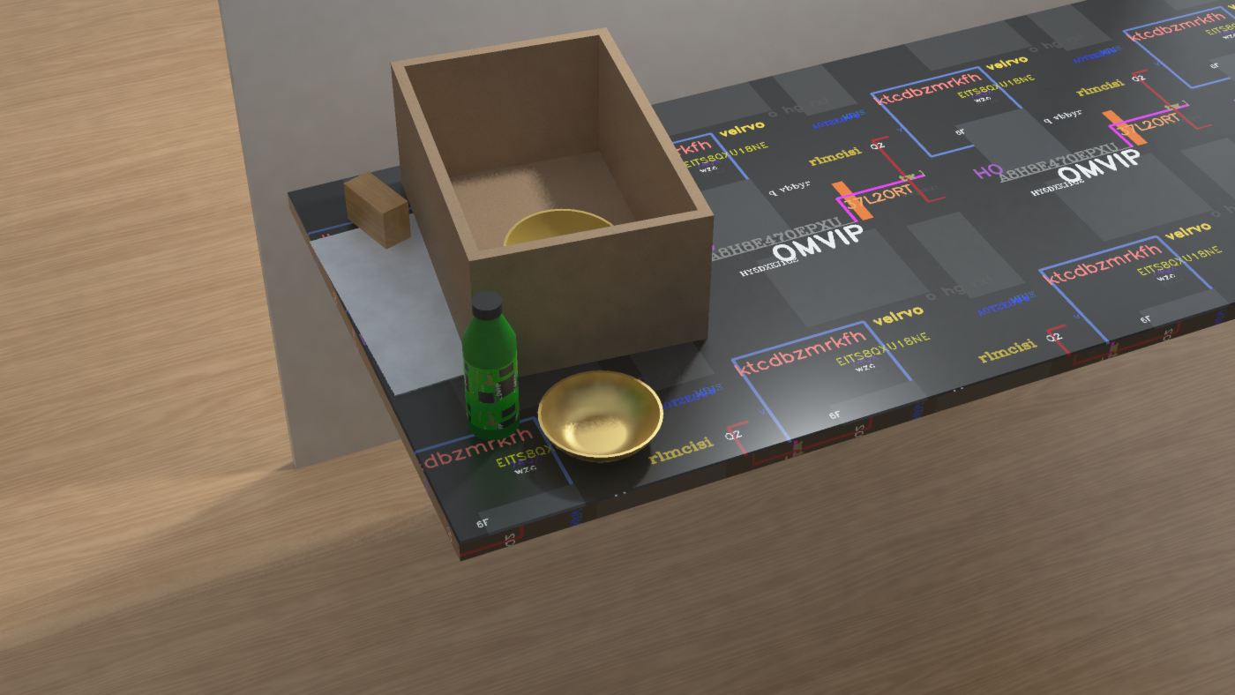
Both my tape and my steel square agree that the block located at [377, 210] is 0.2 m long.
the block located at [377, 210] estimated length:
0.2 m
